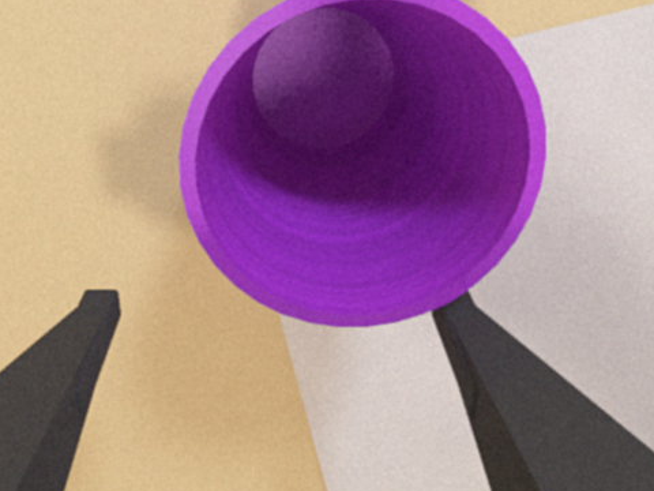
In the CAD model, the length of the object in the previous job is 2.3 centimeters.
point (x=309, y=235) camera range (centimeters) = 16
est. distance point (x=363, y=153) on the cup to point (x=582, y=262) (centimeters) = 9.1
